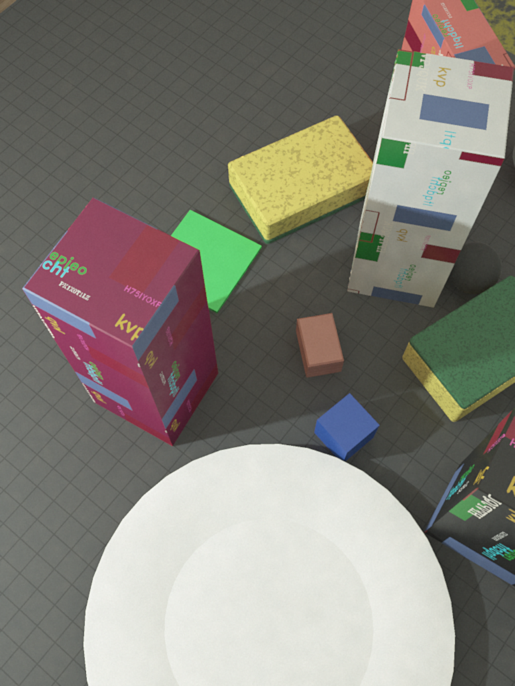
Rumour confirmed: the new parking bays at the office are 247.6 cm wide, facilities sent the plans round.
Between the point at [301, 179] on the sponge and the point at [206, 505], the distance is 28.5 cm.
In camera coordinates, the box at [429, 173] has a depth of 47.2 cm.
